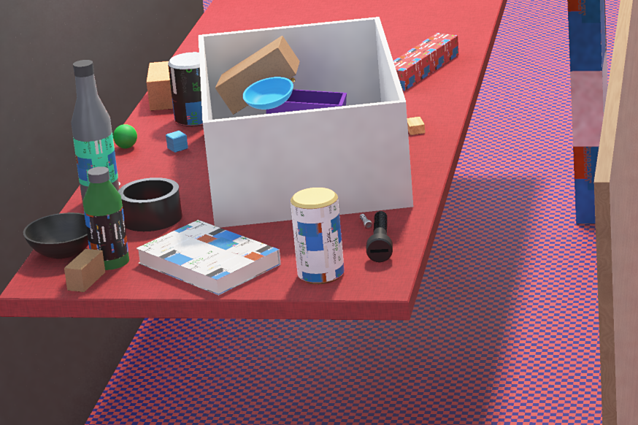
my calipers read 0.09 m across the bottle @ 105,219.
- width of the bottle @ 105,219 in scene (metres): 0.09
